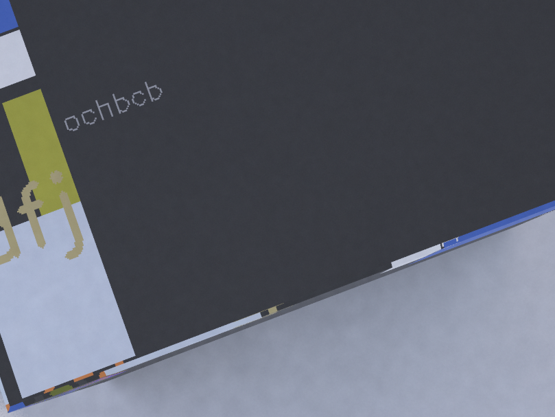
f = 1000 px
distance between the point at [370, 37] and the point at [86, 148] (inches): 2
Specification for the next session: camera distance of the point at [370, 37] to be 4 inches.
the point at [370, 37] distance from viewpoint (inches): 6
